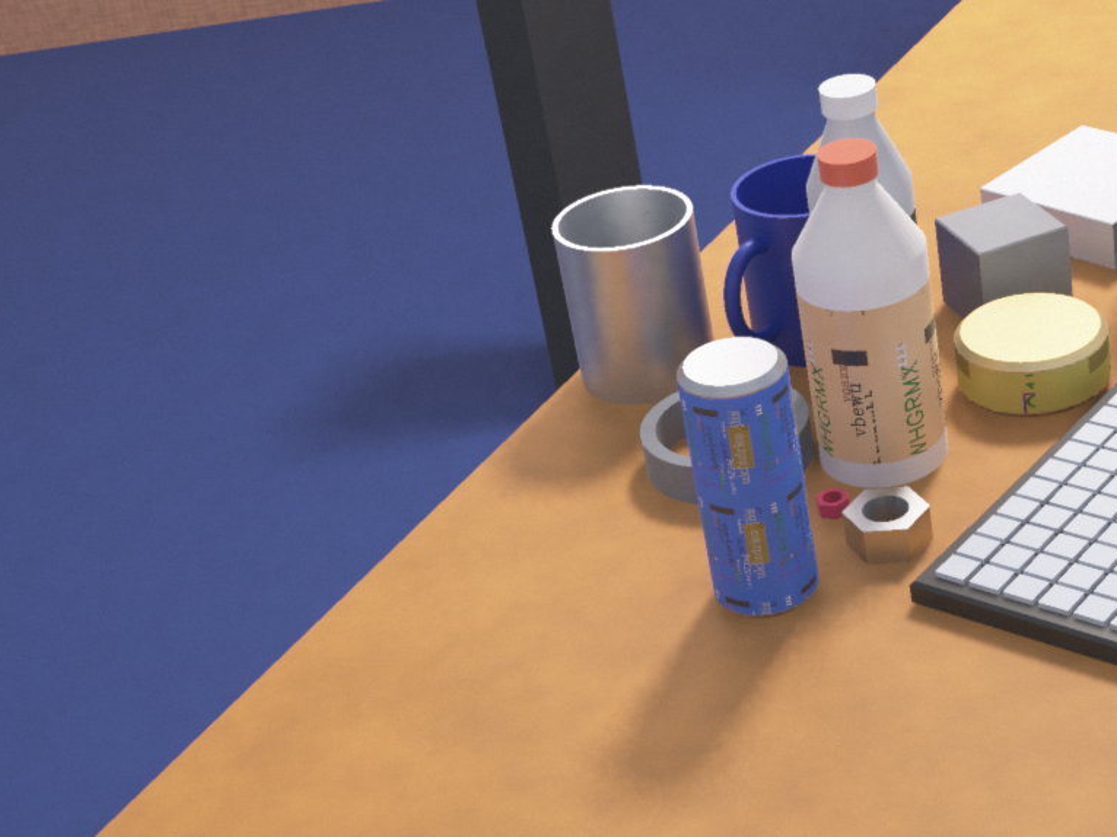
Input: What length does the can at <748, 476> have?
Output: About 5.5 in
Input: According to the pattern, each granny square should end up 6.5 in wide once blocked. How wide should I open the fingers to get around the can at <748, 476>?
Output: About 2 in
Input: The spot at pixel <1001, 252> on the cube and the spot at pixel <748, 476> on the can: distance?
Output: About 11.6 in
